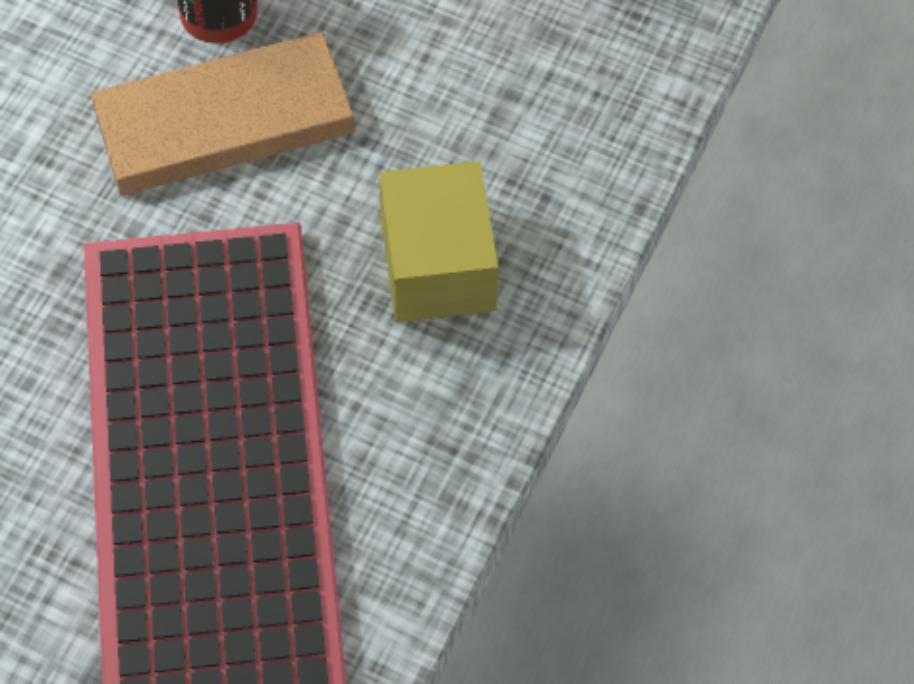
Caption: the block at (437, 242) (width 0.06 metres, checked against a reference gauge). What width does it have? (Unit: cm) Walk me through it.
Actual size = 6.0 cm (your figure)
There's nothing to calculate: the width is 6.0 cm.
